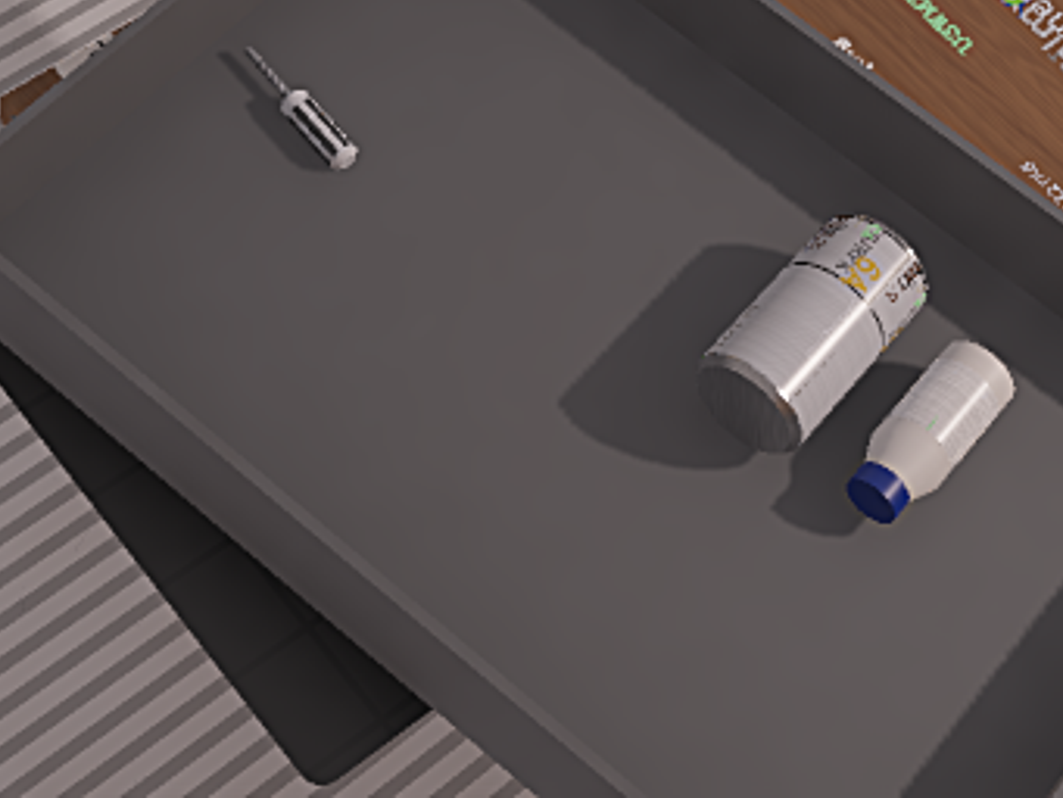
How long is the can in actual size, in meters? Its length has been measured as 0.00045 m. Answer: 0.00045 m can't be right. It looks like about 0.13 m.
